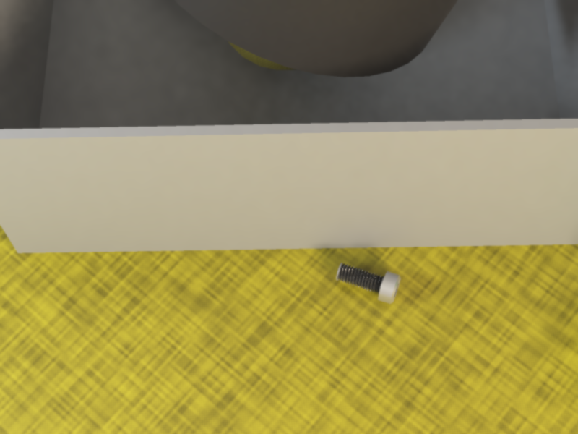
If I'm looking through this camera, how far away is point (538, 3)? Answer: about 640 millimeters
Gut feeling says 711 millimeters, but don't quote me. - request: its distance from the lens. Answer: about 640 millimeters
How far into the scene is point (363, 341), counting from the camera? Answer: about 555 millimeters
